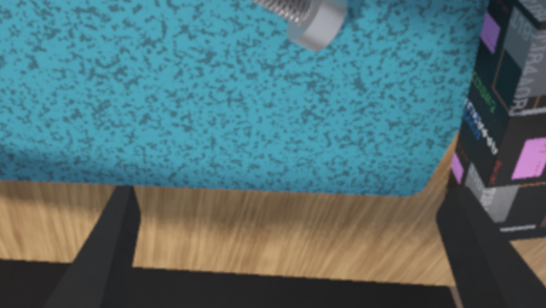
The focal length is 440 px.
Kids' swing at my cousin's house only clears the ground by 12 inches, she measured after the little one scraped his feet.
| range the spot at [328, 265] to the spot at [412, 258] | 3 inches |
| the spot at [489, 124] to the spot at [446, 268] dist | 9 inches |
